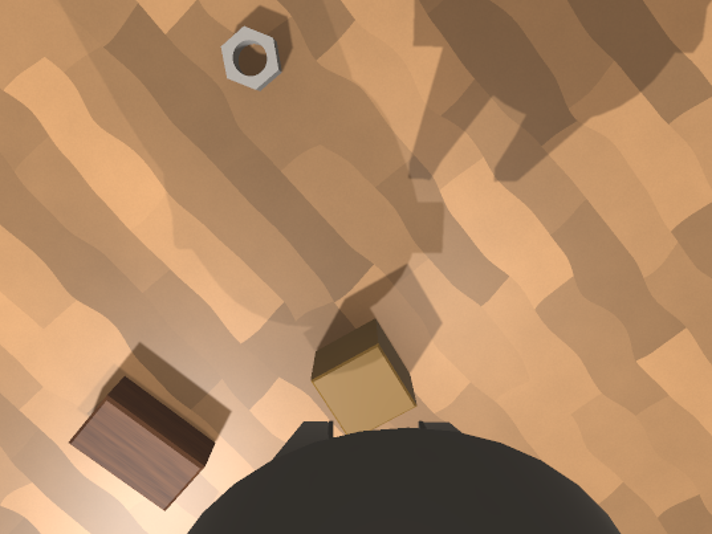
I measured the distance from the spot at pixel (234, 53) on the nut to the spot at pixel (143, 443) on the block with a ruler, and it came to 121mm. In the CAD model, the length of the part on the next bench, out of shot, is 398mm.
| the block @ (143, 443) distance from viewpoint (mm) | 176 |
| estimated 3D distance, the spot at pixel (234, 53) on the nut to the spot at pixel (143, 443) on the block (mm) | 121 |
